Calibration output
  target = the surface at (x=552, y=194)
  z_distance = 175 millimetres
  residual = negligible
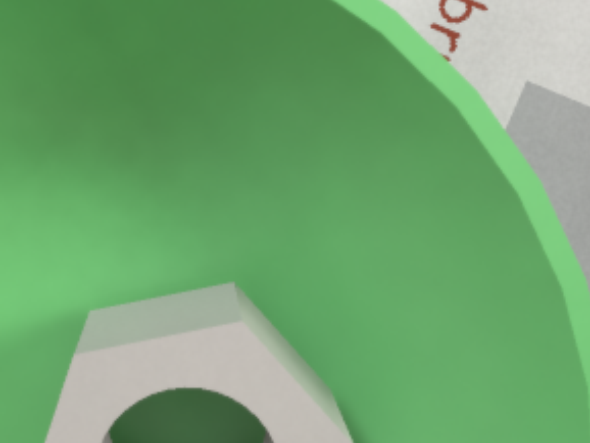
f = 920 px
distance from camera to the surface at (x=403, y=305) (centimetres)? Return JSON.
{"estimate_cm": 15.7}
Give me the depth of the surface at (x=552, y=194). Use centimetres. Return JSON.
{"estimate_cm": 17.5}
